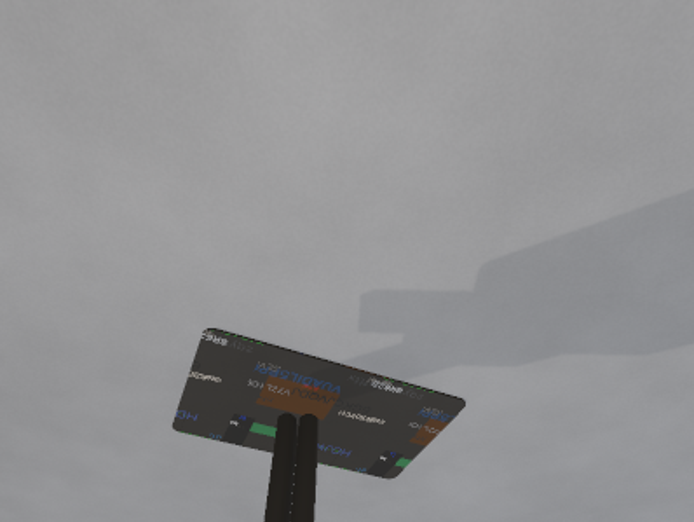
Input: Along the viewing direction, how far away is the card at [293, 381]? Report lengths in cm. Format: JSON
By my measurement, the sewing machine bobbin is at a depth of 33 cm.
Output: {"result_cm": 13.6}
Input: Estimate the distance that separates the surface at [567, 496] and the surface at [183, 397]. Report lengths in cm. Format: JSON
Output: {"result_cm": 15.8}
